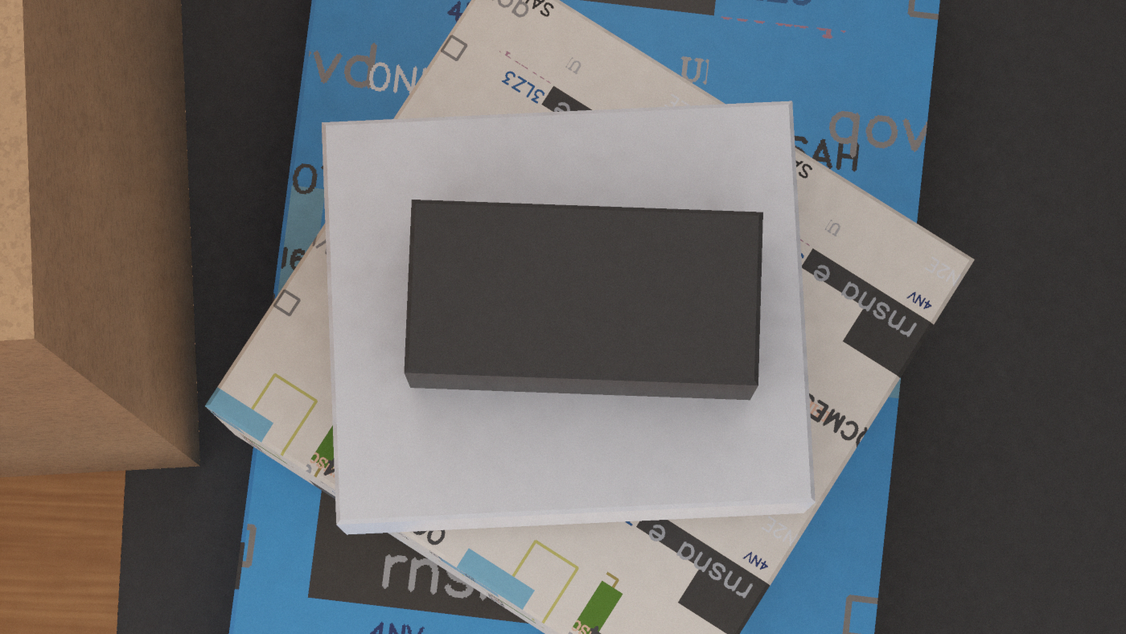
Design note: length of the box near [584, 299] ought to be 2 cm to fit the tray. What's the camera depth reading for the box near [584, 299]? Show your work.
Physical span ≈ 6.2 cm
Edge pixels: (408, 293), (760, 306)
Span in the image = √((760 - 408)² + (306 - 293)²) = 352 px
Focal length ≈ 3140 px
Depth = focal length × physical span / span in the image = 3140 × 6.2 / 352 = 55.3 cm
